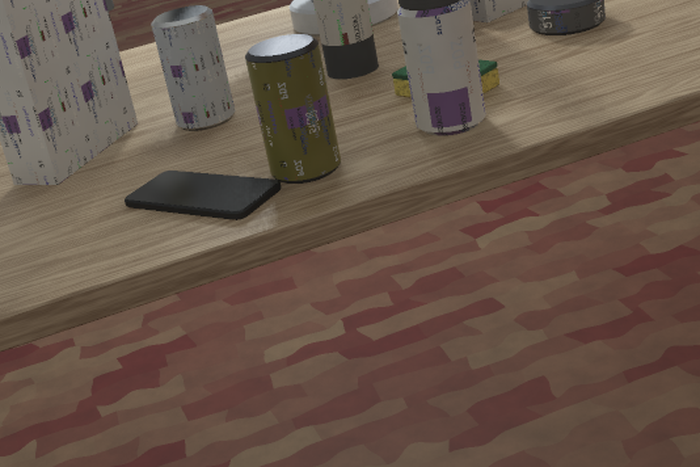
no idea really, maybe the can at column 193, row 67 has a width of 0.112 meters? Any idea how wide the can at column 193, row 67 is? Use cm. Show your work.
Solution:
Depth ≈ 113.2 cm
Endpoints: (164, 75), (224, 61)
Span in the image = √((224 - 164)² + (75 - 61)²) = 62 px
Focal length ≈ 1070 px
Real span = depth × span in the image / focal length = 113.2 × 62 / 1070 = 6.6 cm
